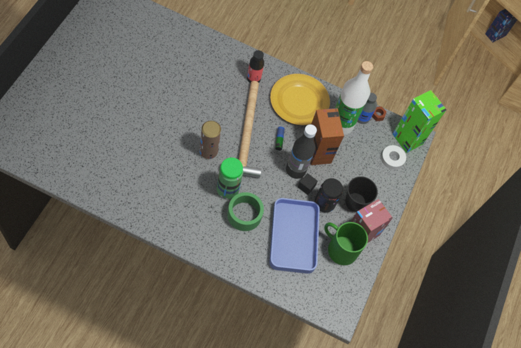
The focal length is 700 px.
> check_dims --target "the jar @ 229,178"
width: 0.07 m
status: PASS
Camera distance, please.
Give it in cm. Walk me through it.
Real span = 7.0 cm (given)
Endpoints: (218, 176), (241, 180)
Apparent span = sqrt((241 - 218)^2 + (180 - 176)^2) = 23 px
Distance = focal length * real span / apparent span = 700 * 7.0 / 23 = 213.0 cm
